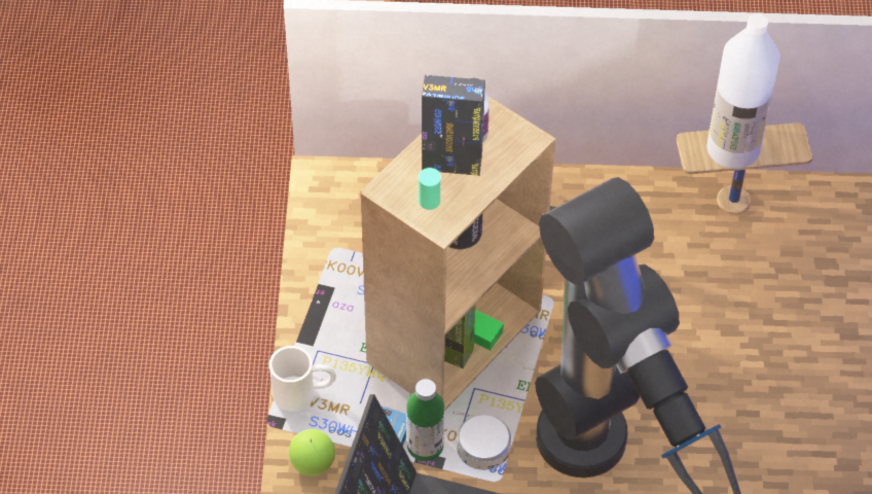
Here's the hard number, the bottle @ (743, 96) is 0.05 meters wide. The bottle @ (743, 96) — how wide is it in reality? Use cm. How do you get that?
Real size = 5.0 cm (from the question)
No estimate is needed, so the answer is 5.0 cm.
